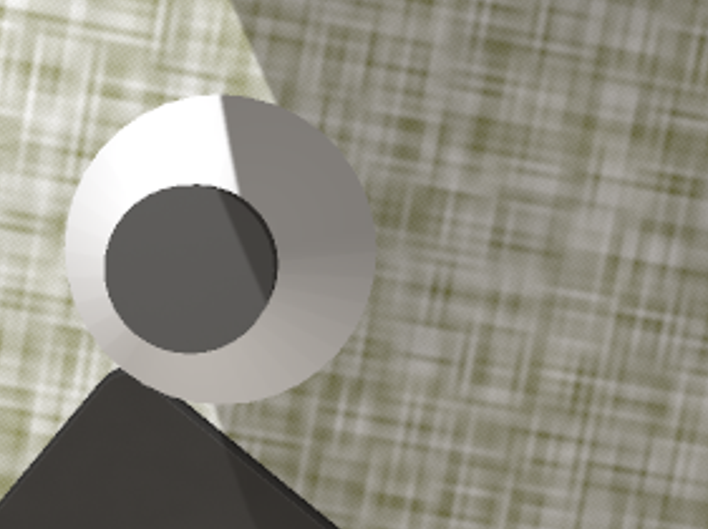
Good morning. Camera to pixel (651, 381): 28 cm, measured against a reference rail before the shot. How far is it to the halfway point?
14 cm
